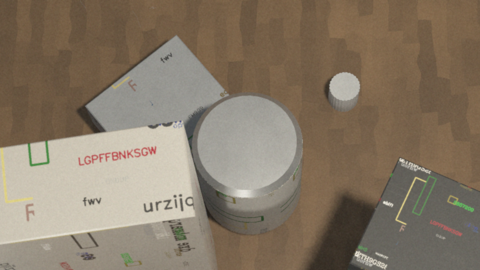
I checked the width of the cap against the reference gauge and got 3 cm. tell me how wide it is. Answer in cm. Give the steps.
Real span = 3.0 cm (your figure)
Answer: 3.0 cm
